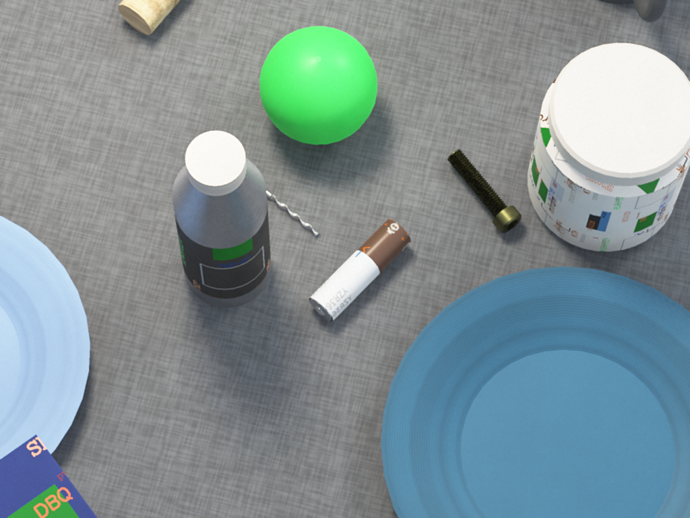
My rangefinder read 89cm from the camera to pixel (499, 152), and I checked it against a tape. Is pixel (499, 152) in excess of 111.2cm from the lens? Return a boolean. False
